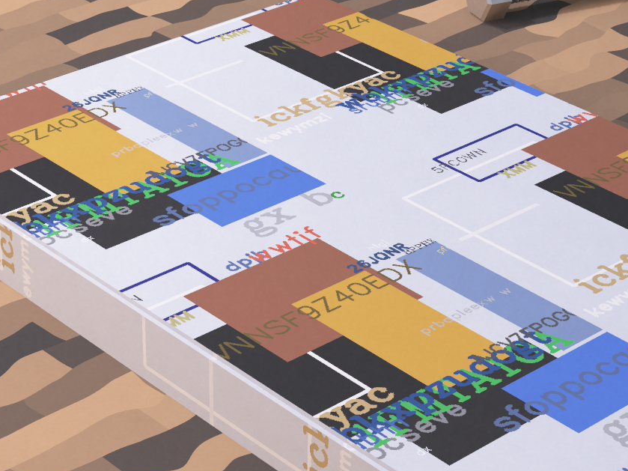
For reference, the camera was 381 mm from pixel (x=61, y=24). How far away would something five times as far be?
1905 mm

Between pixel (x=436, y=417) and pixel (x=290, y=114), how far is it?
~90 mm

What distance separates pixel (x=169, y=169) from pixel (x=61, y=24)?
~88 mm

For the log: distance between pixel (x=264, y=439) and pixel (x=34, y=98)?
~96 mm

